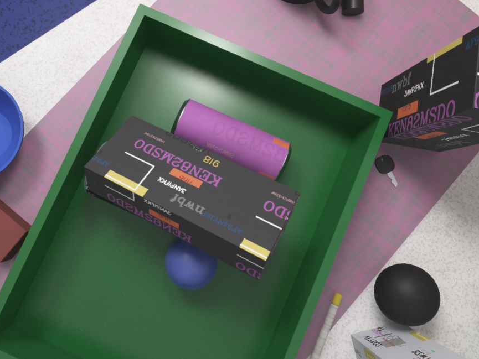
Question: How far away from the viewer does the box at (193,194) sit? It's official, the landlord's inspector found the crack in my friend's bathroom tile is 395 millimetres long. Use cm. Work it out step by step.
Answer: True size ≈ 19.9 cm
Endpoints: (101, 147), (280, 237)
Size in pixels = √((280 − 101)² + (237 − 147)²) = 200 px
Focal length ≈ 470 px
Depth = focal length × true size / size in pixels = 470 × 19.9 / 200 = 46.8 cm
